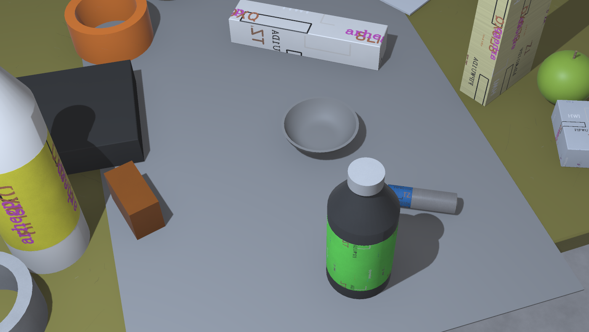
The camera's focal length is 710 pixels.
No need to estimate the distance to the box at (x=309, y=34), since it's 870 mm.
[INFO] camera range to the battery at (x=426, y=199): 725 mm
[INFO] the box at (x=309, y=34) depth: 870 mm
